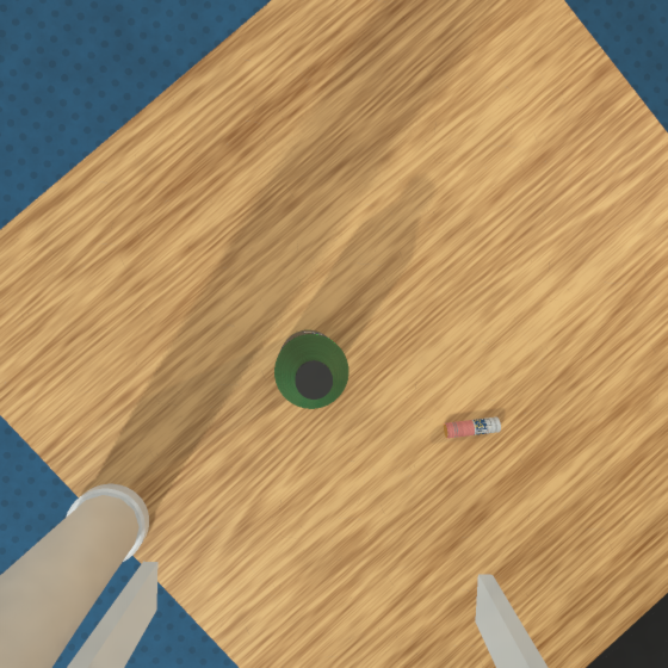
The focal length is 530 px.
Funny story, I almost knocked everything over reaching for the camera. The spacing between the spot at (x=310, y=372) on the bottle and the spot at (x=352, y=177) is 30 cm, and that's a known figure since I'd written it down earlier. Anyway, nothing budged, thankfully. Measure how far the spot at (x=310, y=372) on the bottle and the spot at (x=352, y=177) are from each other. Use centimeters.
It comes to 30 cm.
